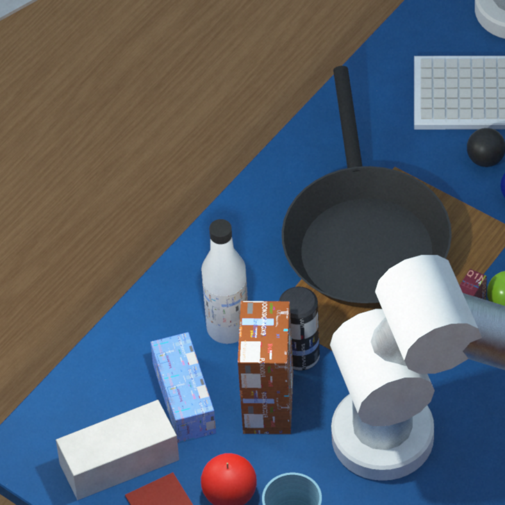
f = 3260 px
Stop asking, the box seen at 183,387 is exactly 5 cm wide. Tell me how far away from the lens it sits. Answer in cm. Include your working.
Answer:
Physical span = 5.0 cm (as stated)
Opposite edges: (162, 394), (203, 380)
Span in pixels = sqrt((203 - 162)^2 + (394 - 380)^2) = 43 px
Distance = focal length * physical span / span in pixels = 3260 * 5.0 / 43 = 379.1 cm
